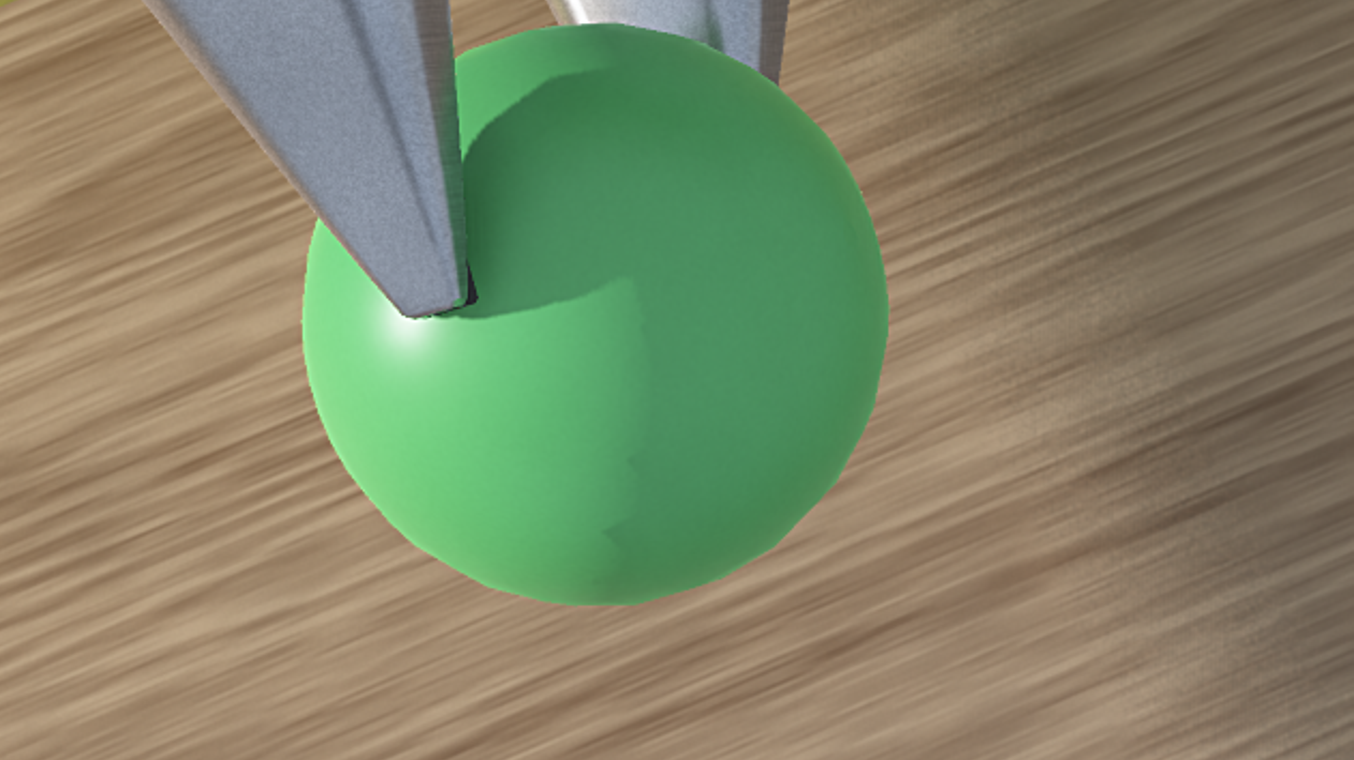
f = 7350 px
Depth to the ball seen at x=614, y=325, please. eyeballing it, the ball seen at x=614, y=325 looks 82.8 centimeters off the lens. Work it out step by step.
Real size ≈ 6.5 cm
Edge pixels: (412, 540), (791, 101)
Size in the image = √((791 − 412)² + (540 − 101)²) = 580 px
Depth = focal length × real size / size in the image = 7350 × 6.5 / 580 = 82.4 cm
